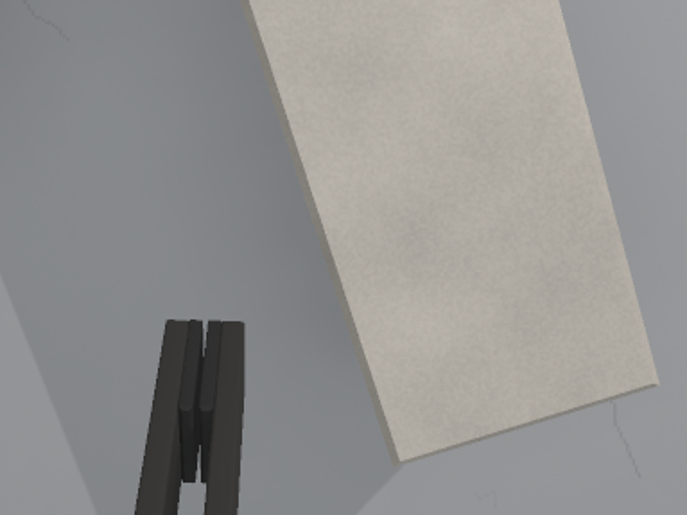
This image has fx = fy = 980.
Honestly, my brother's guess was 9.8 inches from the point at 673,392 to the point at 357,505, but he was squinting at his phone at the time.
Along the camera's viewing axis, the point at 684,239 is 9.3 inches out.
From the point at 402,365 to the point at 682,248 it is 3.7 inches.
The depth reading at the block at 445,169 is 6.6 inches.
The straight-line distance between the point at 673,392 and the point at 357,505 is 3.2 inches.
